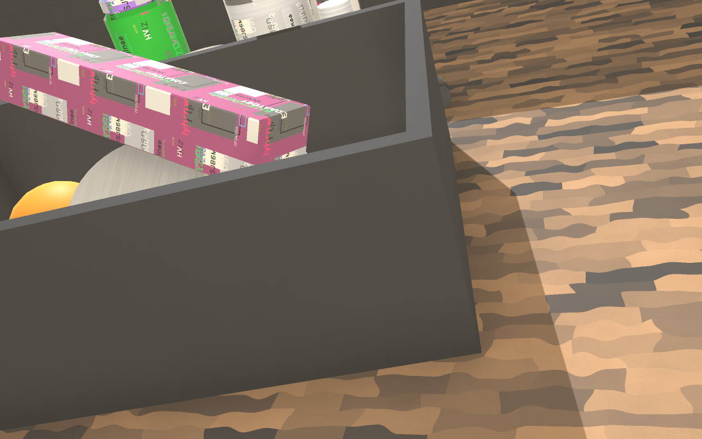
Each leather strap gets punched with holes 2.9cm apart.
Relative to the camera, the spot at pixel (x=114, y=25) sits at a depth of 73.5cm.
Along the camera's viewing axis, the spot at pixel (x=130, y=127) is 40.1cm out.
